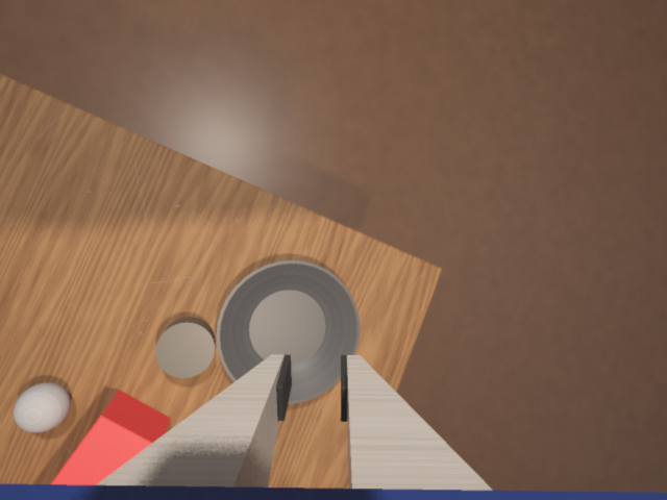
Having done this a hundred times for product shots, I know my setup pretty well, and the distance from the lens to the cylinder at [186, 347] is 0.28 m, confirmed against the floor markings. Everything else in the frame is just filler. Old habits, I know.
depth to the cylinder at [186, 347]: 0.28 m.
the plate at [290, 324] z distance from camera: 0.318 m.
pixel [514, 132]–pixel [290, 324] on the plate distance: 1.115 m.
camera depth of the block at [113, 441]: 0.248 m.
